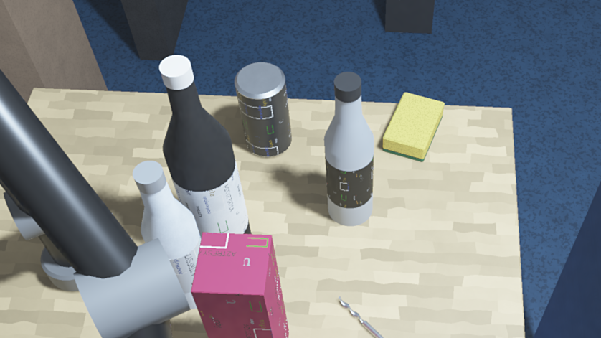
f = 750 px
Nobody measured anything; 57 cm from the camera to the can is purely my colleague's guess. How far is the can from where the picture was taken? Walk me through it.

Physical size ≈ 6.4 cm
Edges: (240, 114), (287, 105)
Apparent size = √((287 - 240)² + (114 - 105)²) = 48 px
Distance from the camera = focal length · physical size / apparent size = 750 · 6.4 / 48 = 100.0 cm
